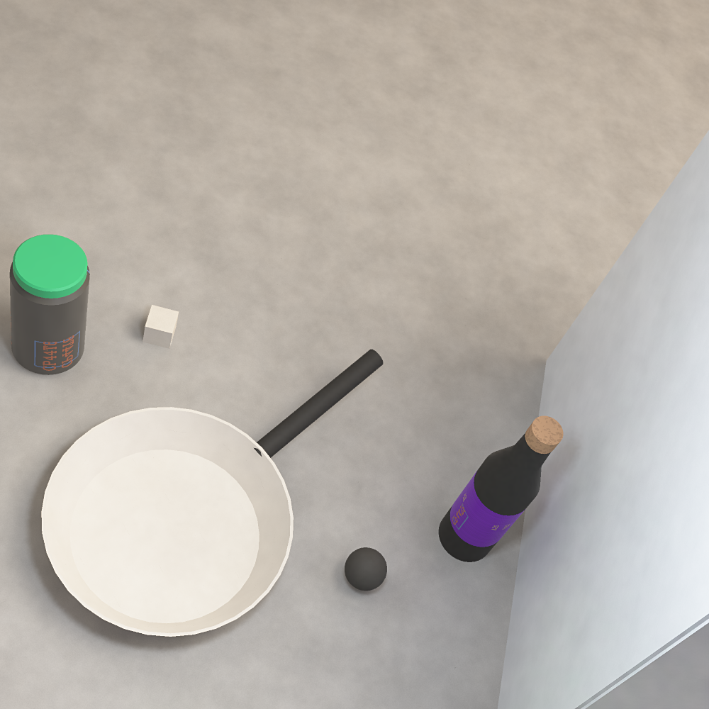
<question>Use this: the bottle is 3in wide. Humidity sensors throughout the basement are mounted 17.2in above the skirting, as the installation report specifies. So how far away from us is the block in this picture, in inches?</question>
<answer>61.3</answer>
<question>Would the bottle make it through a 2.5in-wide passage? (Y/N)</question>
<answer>N.</answer>
